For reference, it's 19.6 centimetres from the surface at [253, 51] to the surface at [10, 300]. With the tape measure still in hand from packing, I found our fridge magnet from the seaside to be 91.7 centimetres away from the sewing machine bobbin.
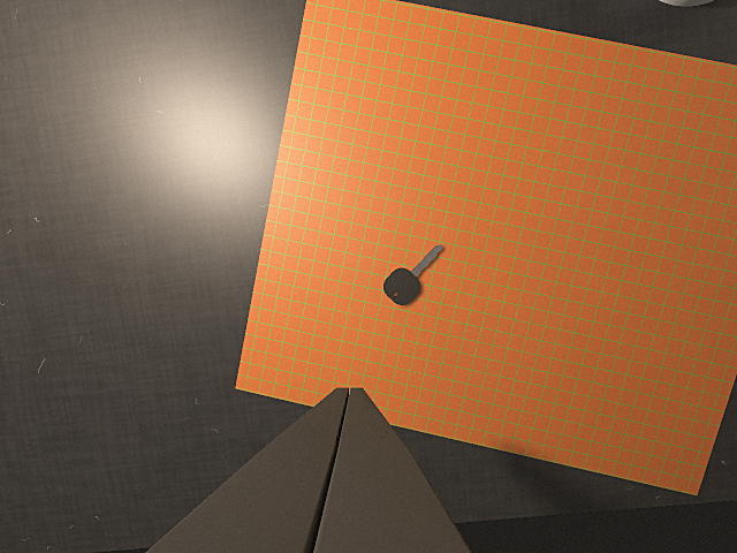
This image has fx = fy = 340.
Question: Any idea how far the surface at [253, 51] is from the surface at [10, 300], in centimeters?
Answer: 19.6 centimetres.

